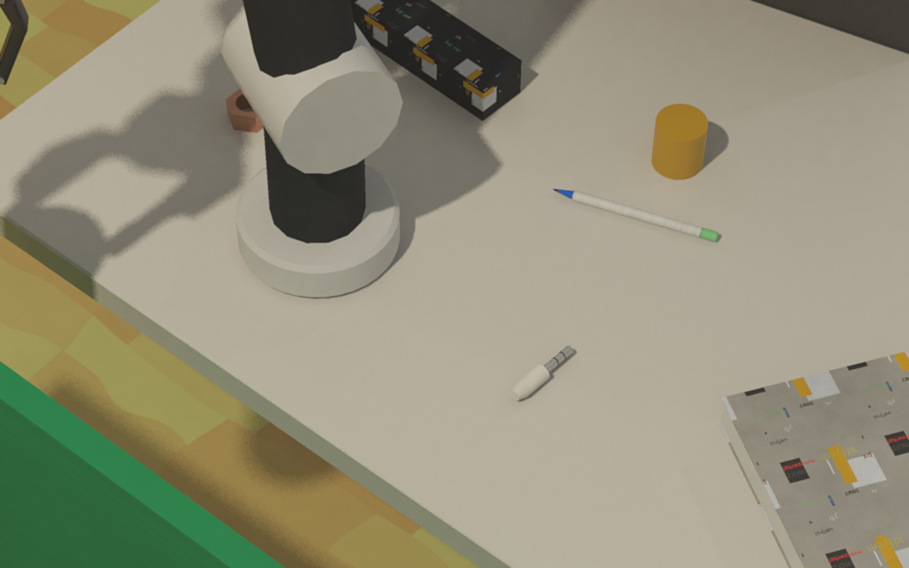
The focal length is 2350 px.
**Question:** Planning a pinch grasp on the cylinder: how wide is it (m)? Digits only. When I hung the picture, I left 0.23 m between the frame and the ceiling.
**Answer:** 0.04

